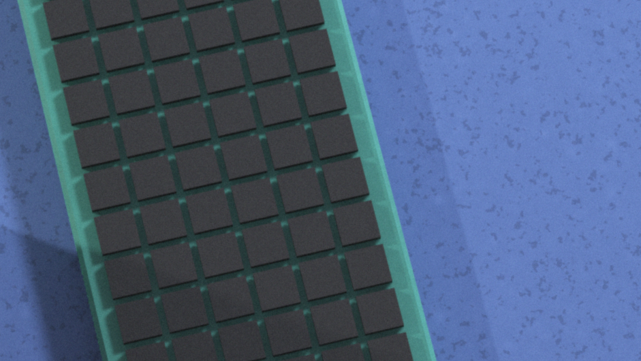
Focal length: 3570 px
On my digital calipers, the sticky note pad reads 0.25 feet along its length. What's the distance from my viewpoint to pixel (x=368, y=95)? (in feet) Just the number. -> 4.8
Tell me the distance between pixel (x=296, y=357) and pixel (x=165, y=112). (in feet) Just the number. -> 0.4
